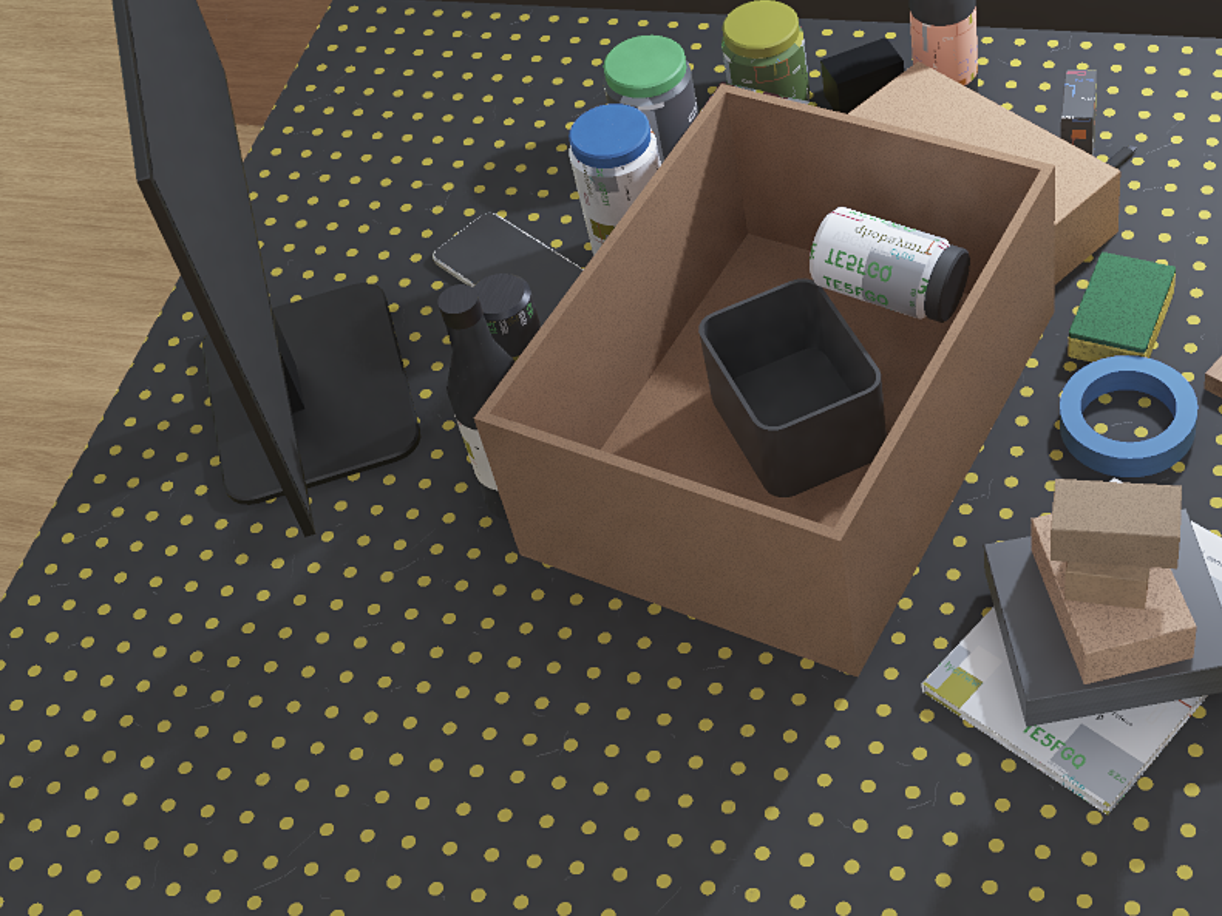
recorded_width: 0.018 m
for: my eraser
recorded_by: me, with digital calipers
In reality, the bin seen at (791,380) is 0.13 m wide.
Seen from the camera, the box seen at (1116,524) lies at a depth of 1.33 m.
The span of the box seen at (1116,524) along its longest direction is 0.08 m.
